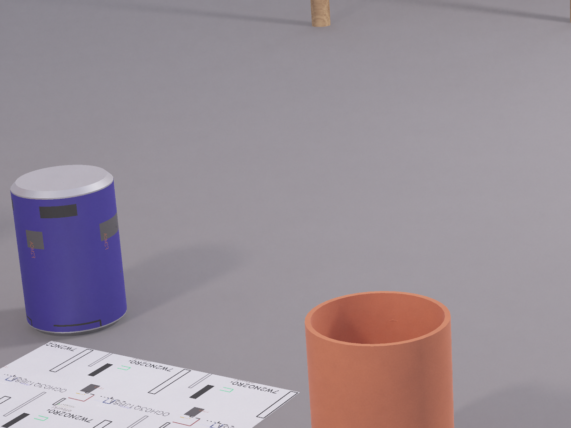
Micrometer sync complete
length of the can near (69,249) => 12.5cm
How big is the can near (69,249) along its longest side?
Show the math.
Physical size = 12.5 cm, as given
There's nothing to calculate: the length is 12.5 cm.
